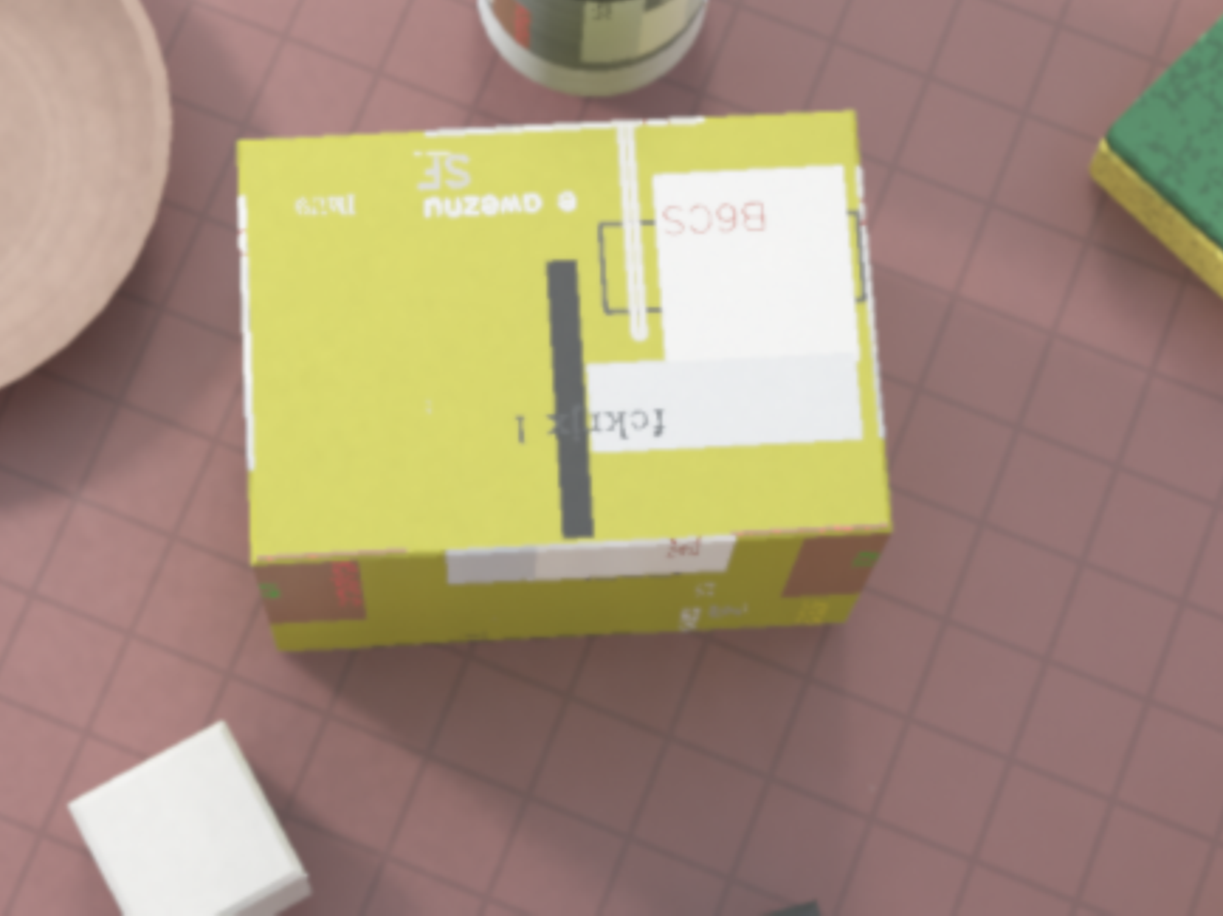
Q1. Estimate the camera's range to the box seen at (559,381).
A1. Approx. 62.9 centimeters.

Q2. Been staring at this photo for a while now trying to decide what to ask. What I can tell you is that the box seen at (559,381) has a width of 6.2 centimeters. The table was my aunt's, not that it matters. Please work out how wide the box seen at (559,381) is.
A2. 6.2 centimeters.

